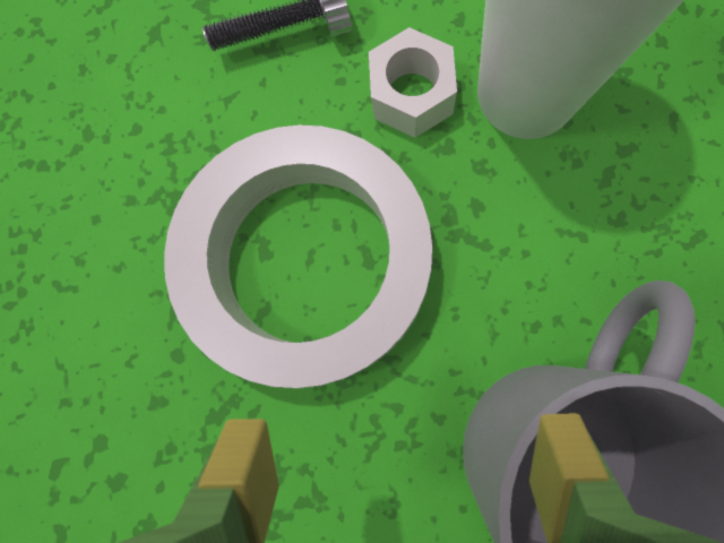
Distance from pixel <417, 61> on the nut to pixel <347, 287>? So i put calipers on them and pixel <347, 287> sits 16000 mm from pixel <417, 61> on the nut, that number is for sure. About 113 mm, going by the photo. Is 16000 mm a typo?
